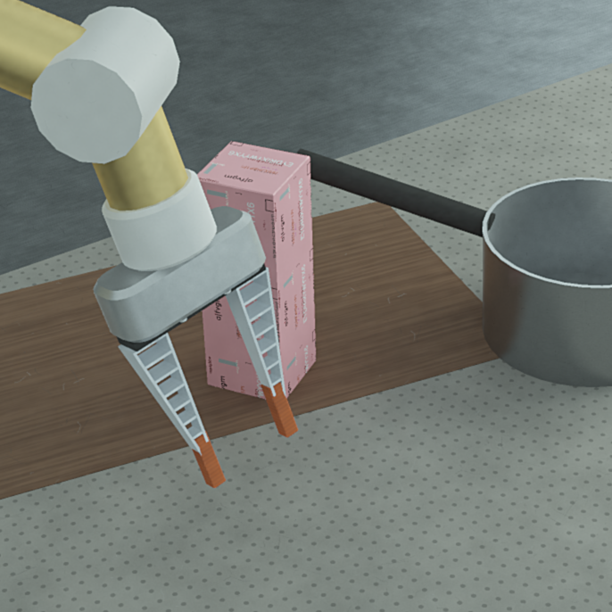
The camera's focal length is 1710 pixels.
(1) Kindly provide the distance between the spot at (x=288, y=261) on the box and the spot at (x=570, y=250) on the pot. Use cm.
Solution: 30 cm
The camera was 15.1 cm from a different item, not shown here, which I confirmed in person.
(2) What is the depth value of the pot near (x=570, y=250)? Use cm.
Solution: 146.6 cm
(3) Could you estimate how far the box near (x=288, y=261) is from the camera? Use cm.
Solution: 128.7 cm
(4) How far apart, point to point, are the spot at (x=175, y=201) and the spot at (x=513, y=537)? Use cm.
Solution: 37.8 cm
